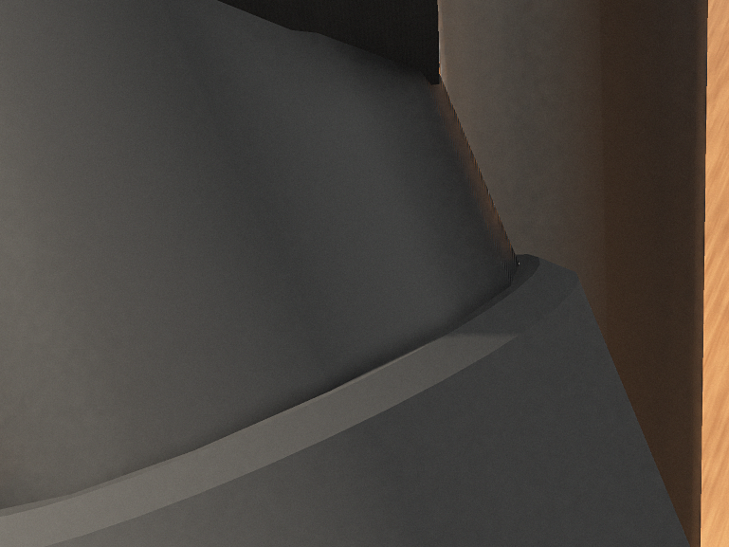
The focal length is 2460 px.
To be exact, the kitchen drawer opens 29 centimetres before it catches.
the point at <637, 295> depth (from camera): 56.8 centimetres
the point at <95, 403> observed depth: 22.5 centimetres
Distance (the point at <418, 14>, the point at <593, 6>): 28.8 centimetres
